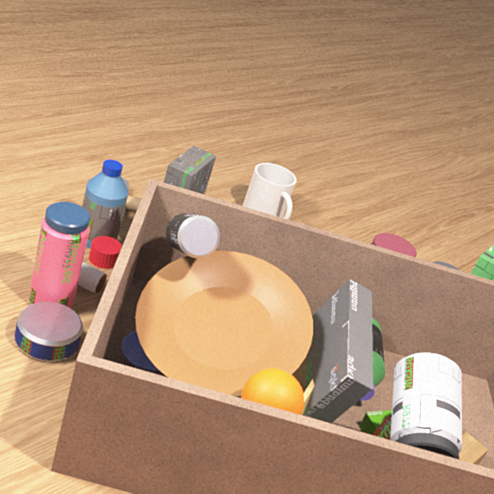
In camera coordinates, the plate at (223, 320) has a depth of 102.2 cm.
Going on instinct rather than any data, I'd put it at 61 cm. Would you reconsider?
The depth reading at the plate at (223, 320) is 102.2 cm.
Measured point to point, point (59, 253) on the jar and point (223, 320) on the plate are 23 cm apart.
